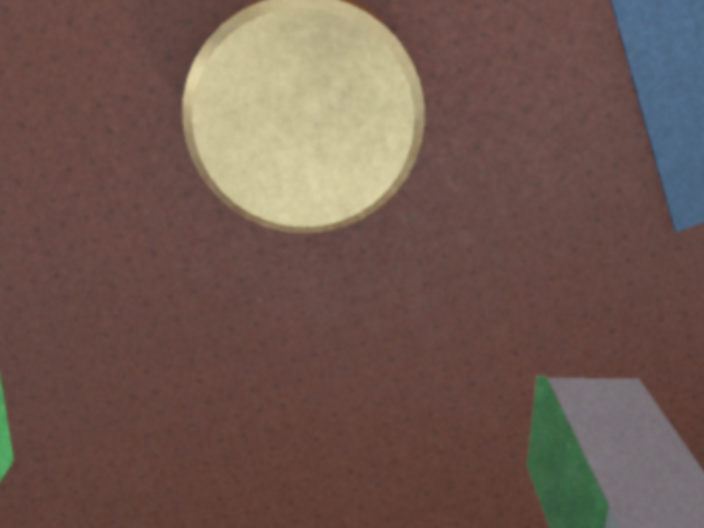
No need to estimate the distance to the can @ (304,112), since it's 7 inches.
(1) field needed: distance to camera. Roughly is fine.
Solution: 7 inches
